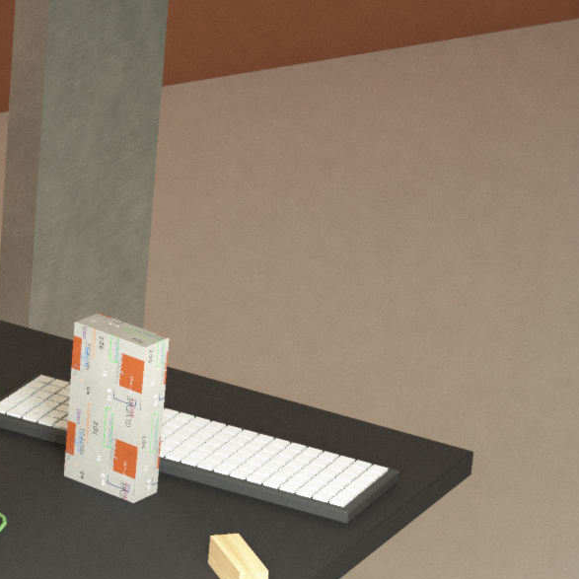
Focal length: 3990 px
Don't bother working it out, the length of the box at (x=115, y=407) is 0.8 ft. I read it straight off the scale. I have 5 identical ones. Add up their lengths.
4 ft.
